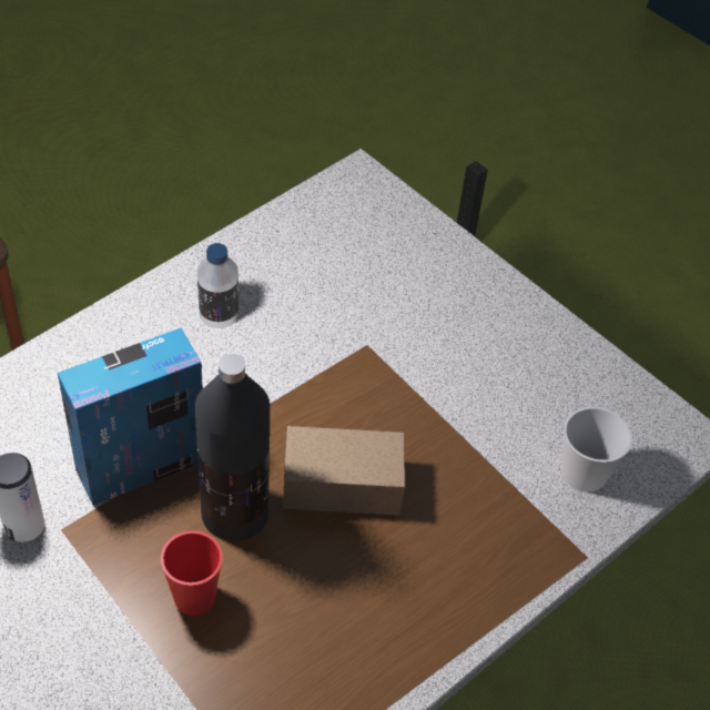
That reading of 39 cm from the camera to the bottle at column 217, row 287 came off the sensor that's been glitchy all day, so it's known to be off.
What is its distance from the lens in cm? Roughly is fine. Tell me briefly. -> The bottle at column 217, row 287 is at a depth of 181 cm.
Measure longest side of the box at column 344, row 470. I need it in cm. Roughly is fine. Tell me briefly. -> The longest visible dimension of the box at column 344, row 470 is 15 cm.
